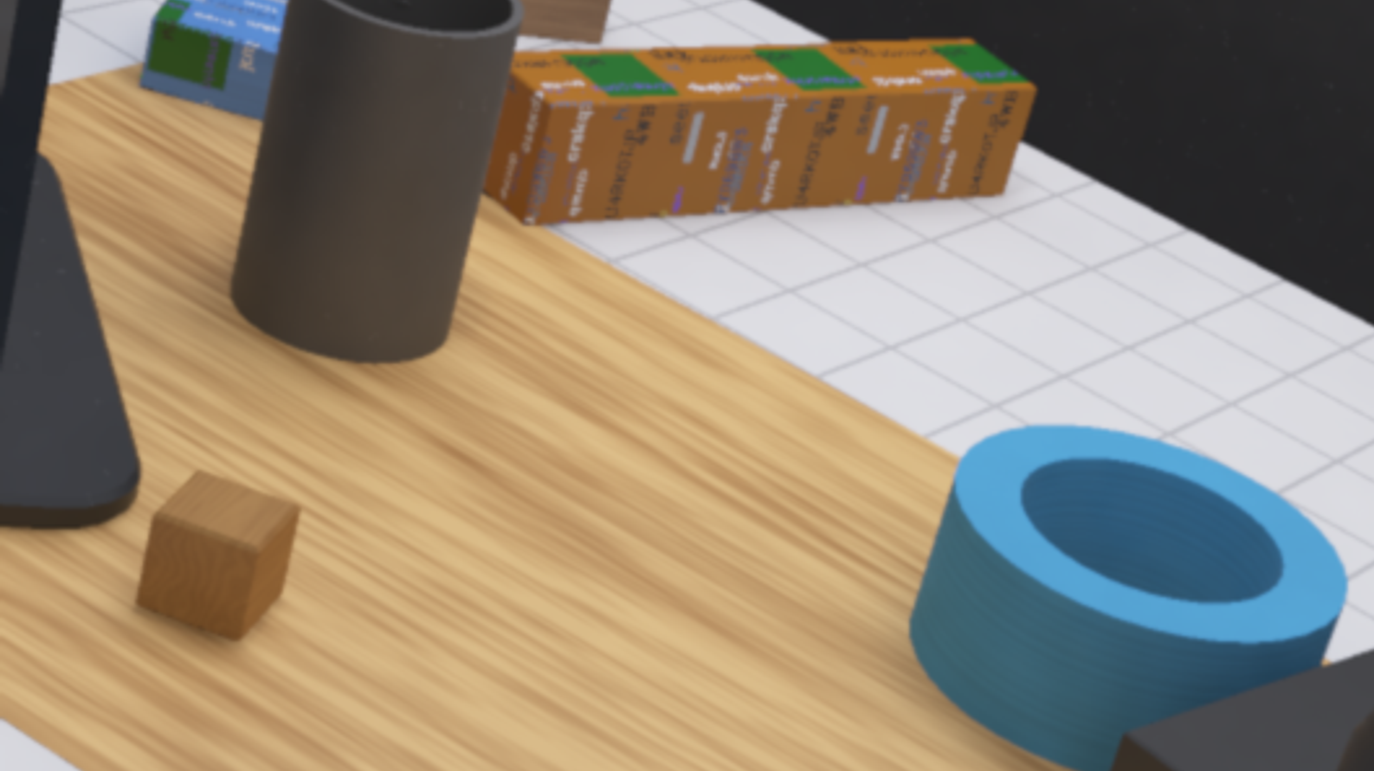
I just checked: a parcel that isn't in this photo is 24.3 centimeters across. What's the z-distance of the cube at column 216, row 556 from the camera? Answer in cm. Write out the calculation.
Real span ≈ 3.6 cm
Opposite edges: (149, 531), (284, 579)
Apparent span = √((284 - 149)² + (579 - 531)²) = 143 px
Focal length ≈ 3610 px
Depth = focal length · real span / apparent span = 3610 · 3.6 / 143 = 90.9 cm
